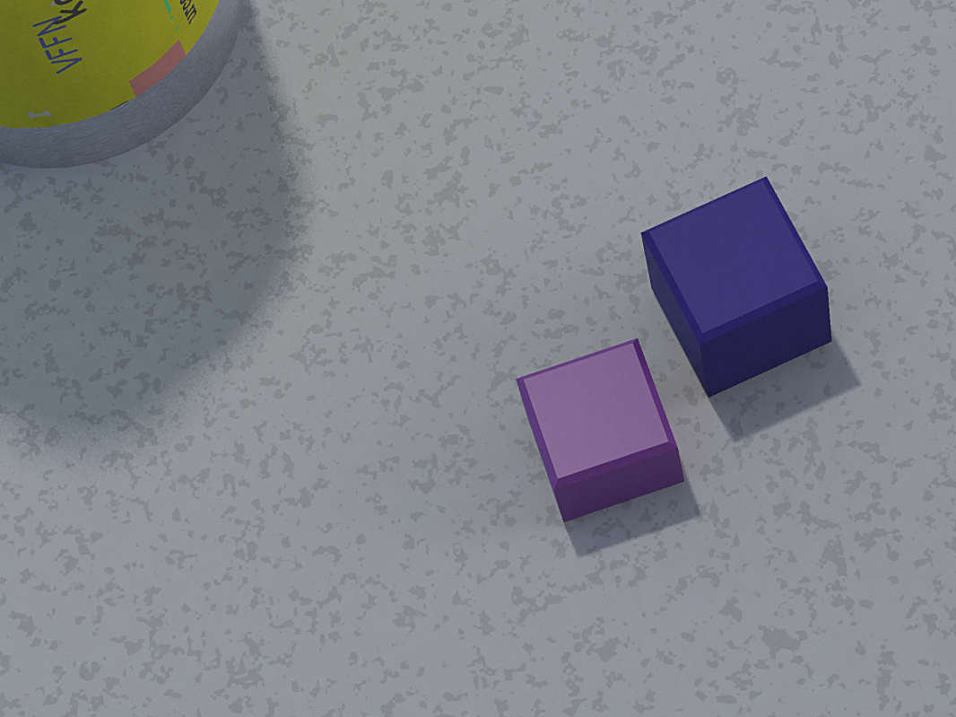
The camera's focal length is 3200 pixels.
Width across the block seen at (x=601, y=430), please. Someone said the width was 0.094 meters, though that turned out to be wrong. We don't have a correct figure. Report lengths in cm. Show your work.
Depth ~ 52.6 cm
Edges: (539, 450), (663, 408)
Span in pixels = sqrt((663 - 539)**2 + (450 - 408)**2) = 131 px
Physical span = depth * span in pixels / focal length = 52.6 * 131 / 3200 = 2.2 cm
